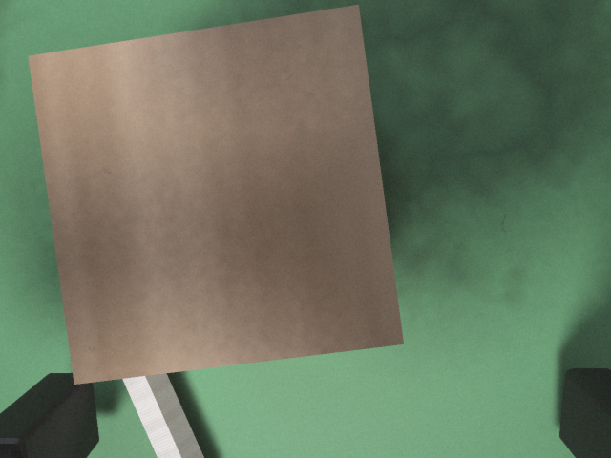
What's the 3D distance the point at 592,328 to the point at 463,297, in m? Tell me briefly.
About 0.025 m, straight-line.
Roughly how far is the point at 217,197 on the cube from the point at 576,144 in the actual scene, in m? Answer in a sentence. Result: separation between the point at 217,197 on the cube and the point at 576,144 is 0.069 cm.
About 0.069 m, going by the photo. Is 0.069 cm a typo?
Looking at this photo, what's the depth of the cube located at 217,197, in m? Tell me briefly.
Estimated at 0.05 m.
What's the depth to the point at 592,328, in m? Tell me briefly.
Somewhere near 0.082 m.
